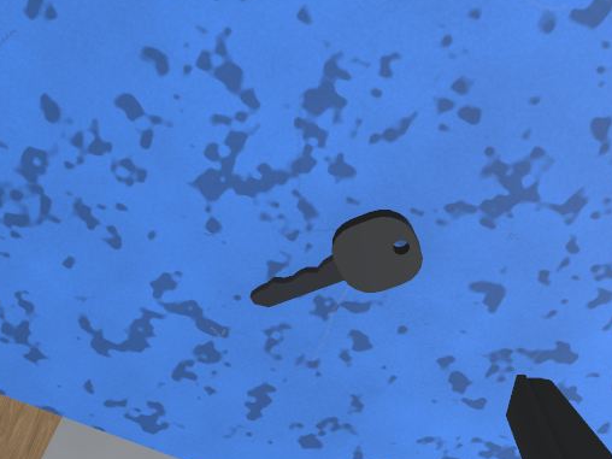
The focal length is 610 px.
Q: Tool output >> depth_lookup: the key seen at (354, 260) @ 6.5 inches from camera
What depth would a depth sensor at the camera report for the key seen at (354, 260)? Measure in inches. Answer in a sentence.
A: The camera depth at the key seen at (354, 260) is 6.5 inches.
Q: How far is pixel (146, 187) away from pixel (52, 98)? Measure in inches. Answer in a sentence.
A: In the real scene, pixel (146, 187) and pixel (52, 98) are separated by 1.2 inches, point to point.
